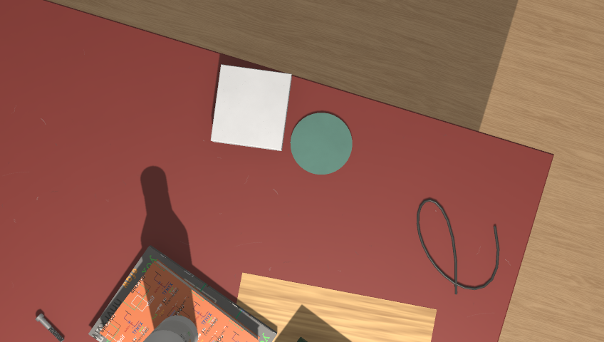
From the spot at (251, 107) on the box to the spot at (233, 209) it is 15.5cm.
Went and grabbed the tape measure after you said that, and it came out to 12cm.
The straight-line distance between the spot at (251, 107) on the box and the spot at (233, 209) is 12cm.
